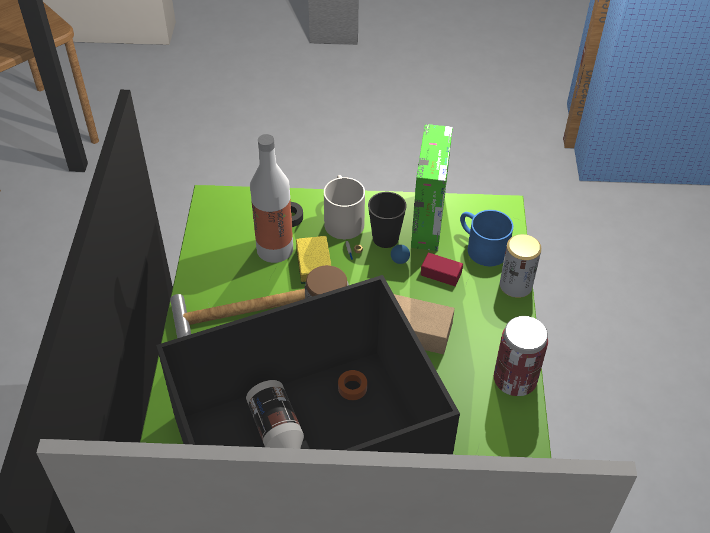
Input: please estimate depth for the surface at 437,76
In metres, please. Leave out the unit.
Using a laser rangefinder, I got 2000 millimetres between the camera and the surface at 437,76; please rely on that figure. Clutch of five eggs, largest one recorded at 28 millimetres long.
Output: 2
